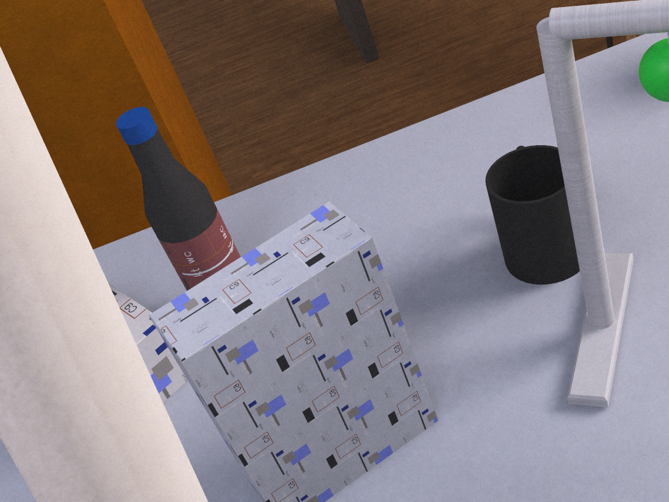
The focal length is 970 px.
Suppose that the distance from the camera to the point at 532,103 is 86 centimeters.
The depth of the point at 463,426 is 62.4 centimeters.
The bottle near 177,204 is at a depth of 68.4 centimeters.
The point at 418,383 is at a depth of 60.5 centimeters.
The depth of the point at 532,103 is 86 centimeters.
